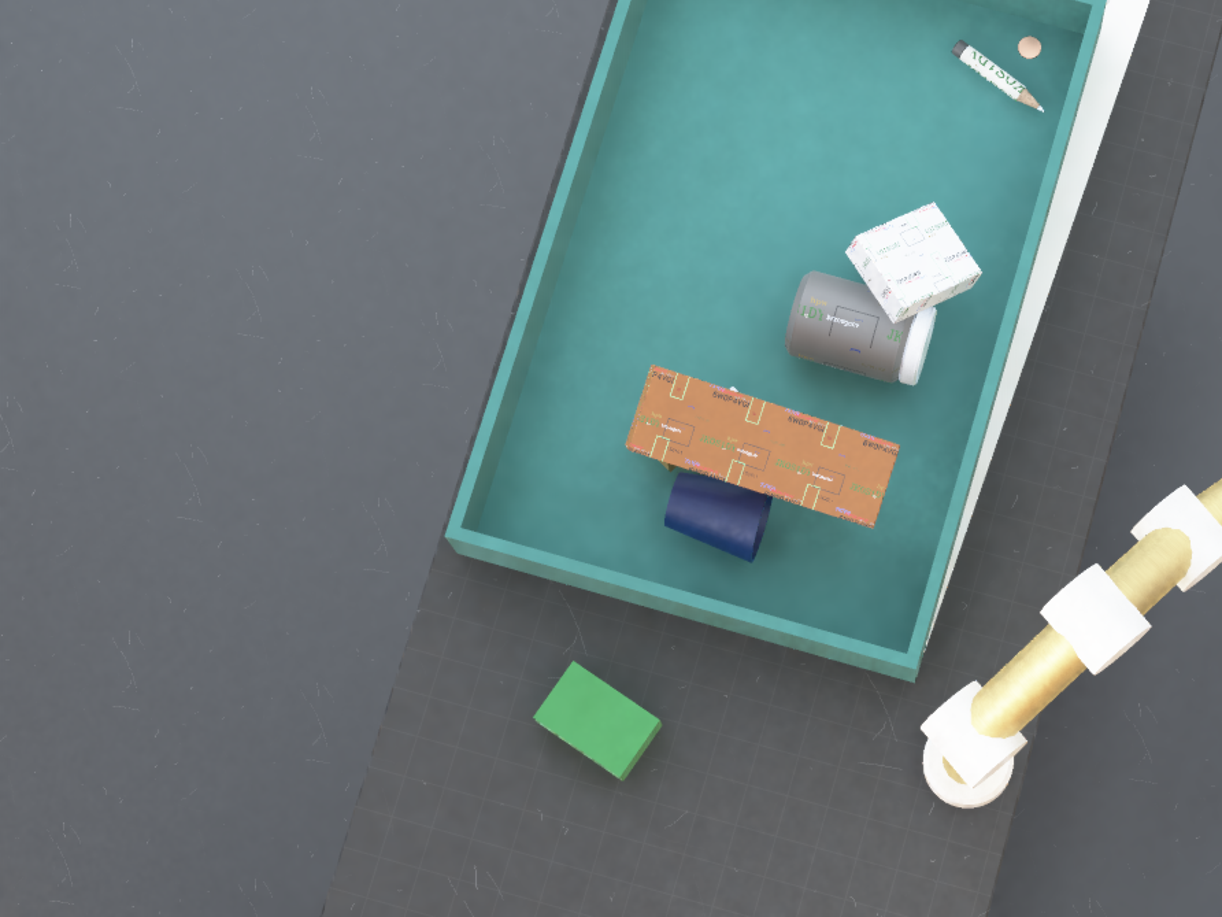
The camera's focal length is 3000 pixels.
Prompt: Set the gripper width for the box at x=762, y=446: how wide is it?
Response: Around 0.07 metres, I'd say.

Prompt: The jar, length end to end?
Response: Roughly 0.12 metres at its longest.

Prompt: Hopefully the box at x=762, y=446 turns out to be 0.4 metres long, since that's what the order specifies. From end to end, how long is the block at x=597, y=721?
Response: Maybe 0.09 metres.

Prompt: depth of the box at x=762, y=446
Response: Looks like 2.4 metres.

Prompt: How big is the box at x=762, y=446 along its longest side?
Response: 0.21 metres or so.

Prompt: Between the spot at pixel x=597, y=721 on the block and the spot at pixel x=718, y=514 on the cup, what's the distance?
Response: It comes to 0.2 metres.

